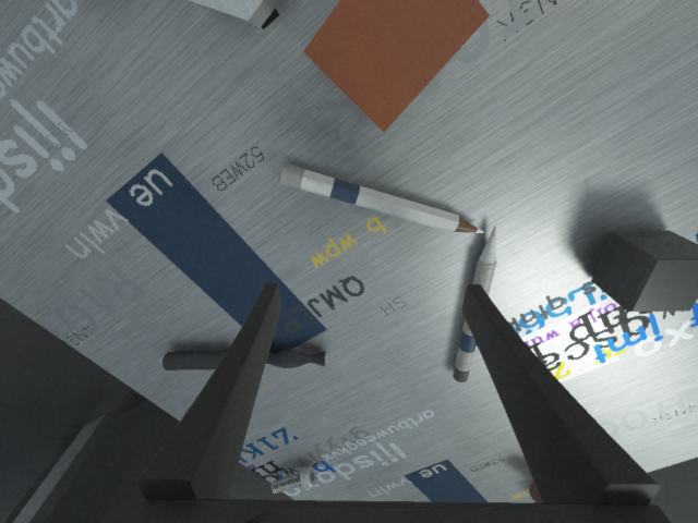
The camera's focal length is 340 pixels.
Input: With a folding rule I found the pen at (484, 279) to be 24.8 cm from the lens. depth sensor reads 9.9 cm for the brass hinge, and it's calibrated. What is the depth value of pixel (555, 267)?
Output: 25.8 cm
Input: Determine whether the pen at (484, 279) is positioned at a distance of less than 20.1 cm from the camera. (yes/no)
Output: No
